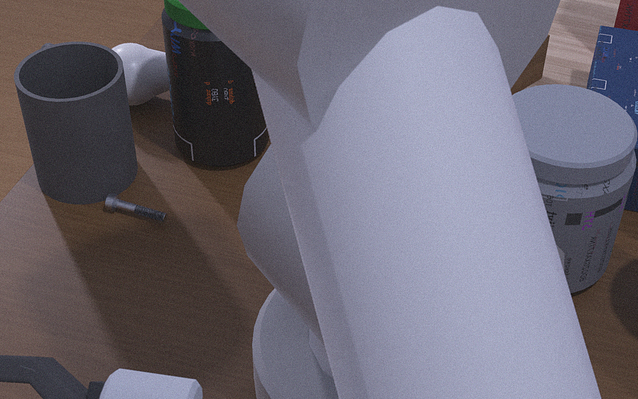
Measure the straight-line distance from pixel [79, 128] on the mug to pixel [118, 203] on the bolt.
0.057 m
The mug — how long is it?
0.104 m
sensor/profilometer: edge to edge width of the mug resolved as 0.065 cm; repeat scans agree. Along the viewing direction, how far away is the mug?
0.6 m
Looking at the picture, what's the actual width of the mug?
I think there's been a mix-up: it looks like 0.065 m, not 0.065 cm.
